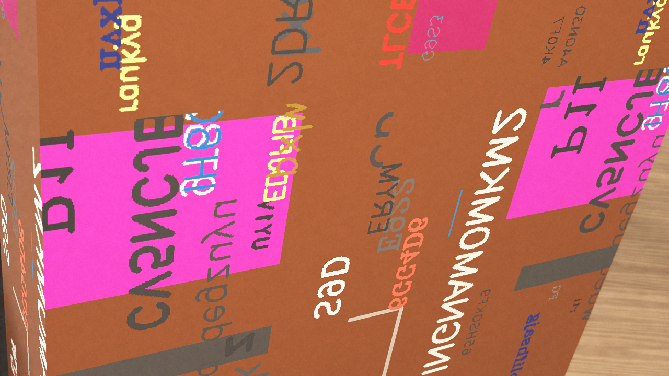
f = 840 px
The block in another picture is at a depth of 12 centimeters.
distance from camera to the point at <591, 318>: 147 centimeters
